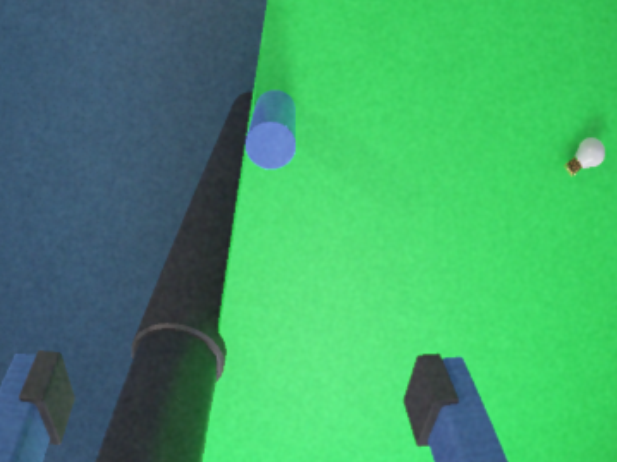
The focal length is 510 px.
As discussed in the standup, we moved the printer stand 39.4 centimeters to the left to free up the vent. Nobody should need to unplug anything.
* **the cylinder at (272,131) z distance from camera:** 28.4 centimeters
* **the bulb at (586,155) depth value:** 36.1 centimeters
